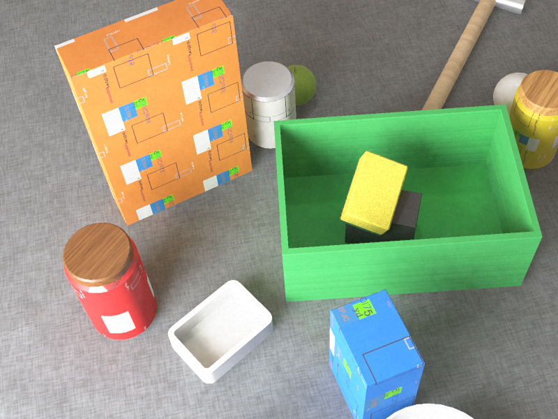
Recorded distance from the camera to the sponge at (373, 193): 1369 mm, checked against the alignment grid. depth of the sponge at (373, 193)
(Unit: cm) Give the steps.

Depth: about 136.9 cm (your figure)
No estimate is needed, so the answer is 136.9 cm.
